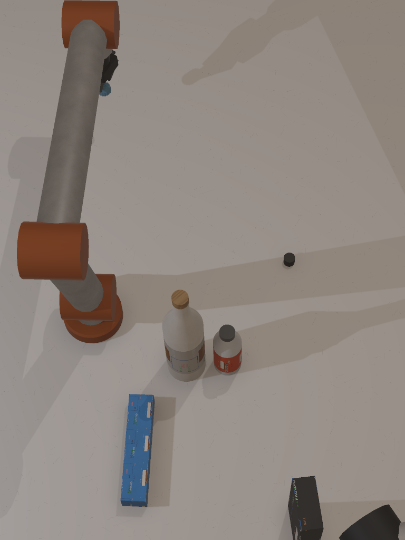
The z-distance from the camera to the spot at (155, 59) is 2.54 m.
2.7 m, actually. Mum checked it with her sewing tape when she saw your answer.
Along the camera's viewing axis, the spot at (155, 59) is 2.7 m out.
